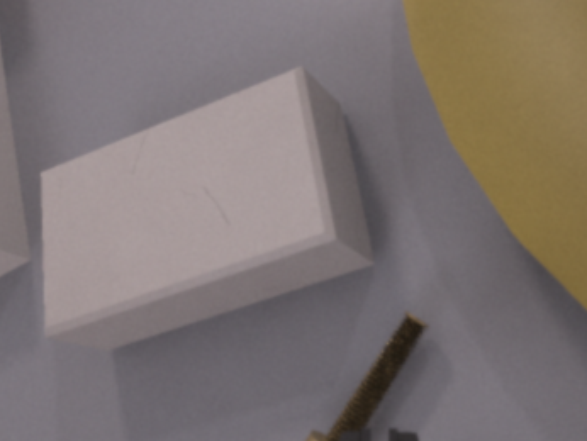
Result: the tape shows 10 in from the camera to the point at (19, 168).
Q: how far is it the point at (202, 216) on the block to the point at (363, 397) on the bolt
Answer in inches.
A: 2 in
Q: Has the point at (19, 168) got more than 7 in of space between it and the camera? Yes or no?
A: Yes
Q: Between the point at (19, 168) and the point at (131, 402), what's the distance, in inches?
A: 3 in
